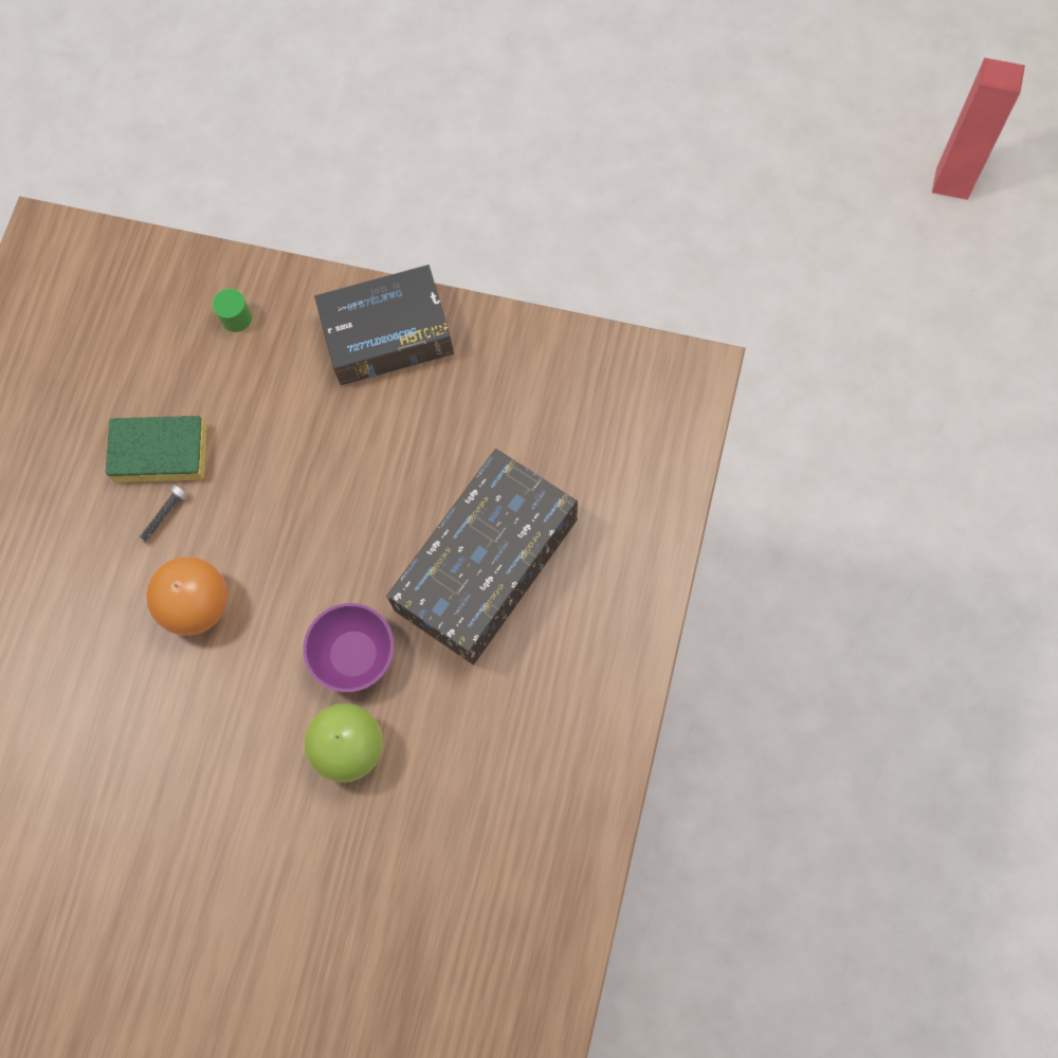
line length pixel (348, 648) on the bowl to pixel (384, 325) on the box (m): 0.32
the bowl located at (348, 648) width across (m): 0.08
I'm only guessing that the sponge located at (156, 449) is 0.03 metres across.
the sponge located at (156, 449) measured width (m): 0.06
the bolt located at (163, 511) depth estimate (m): 1.38
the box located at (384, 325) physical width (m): 0.12
